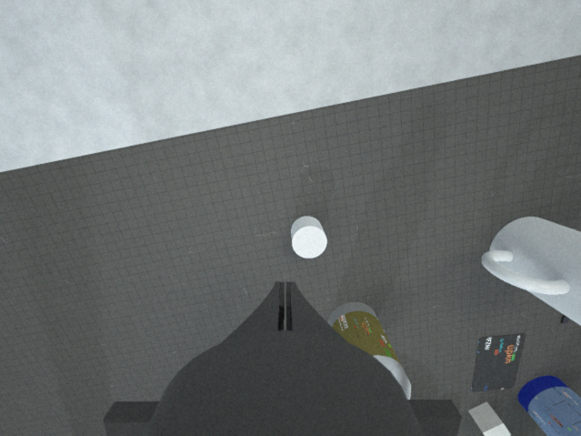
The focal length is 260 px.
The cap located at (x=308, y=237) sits 227 mm from the camera.
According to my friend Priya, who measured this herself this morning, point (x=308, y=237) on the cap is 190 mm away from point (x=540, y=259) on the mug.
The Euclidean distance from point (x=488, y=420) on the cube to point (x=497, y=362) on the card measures 75 mm.
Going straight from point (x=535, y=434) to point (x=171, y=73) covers 1172 mm.
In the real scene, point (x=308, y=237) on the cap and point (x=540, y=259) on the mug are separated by 190 mm, point to point.
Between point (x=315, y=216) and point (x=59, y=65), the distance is 1088 mm.
